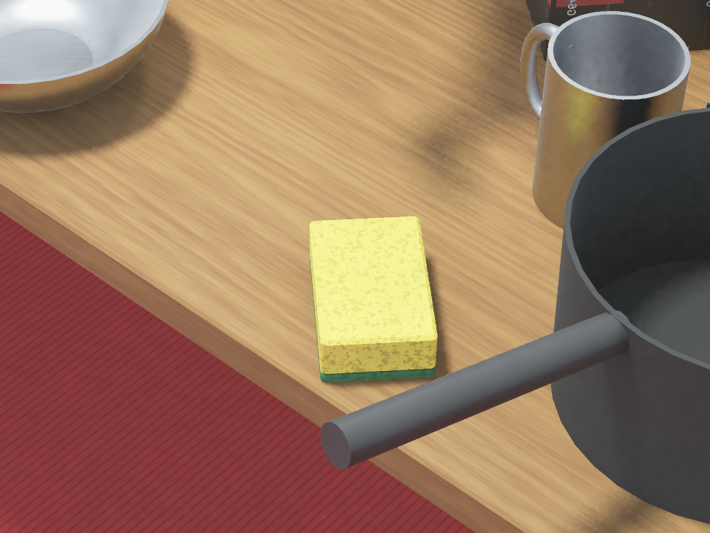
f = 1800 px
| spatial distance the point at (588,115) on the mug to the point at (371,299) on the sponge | 16.1 centimeters. |
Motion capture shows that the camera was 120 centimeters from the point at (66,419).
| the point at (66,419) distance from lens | 120 centimeters. |
